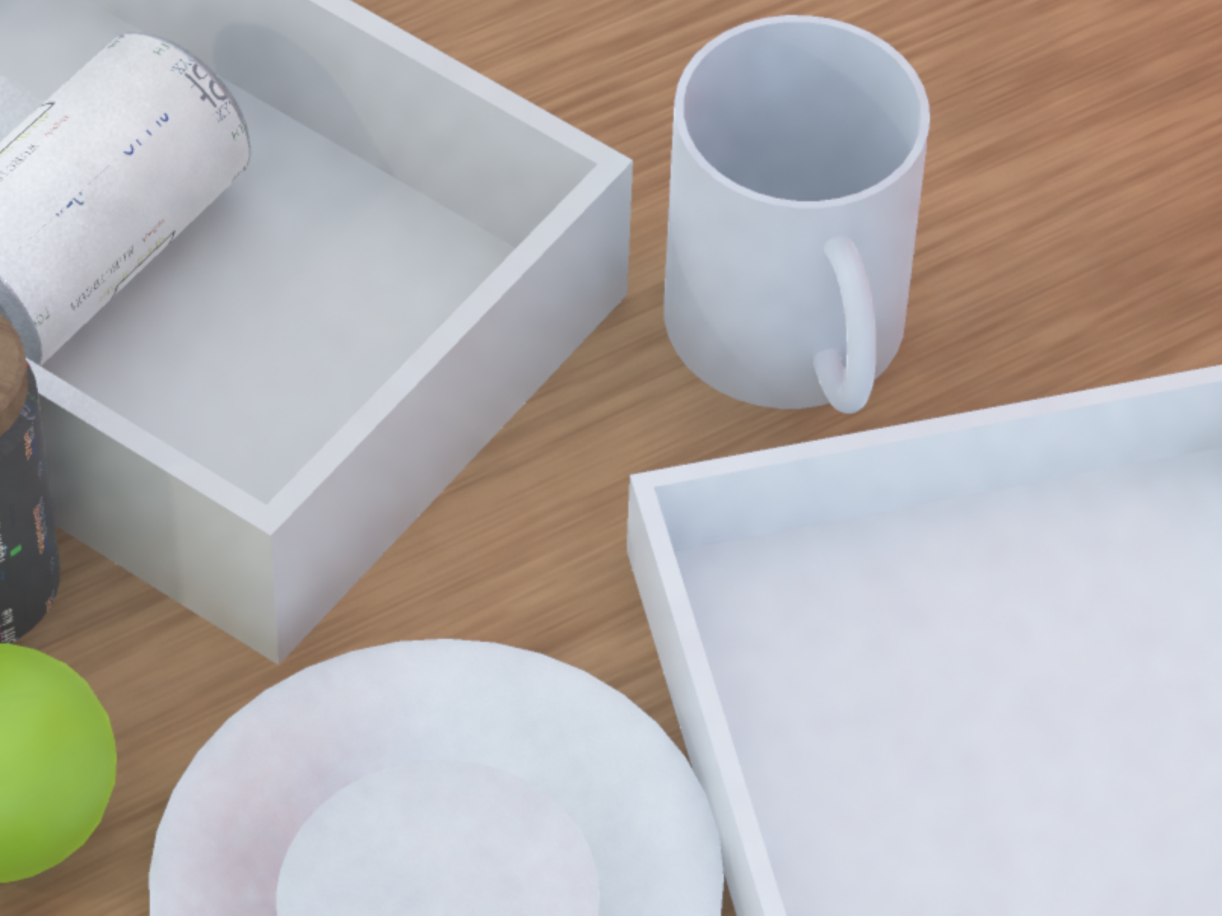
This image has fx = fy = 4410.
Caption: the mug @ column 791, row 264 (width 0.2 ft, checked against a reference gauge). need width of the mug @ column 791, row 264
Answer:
0.2 ft
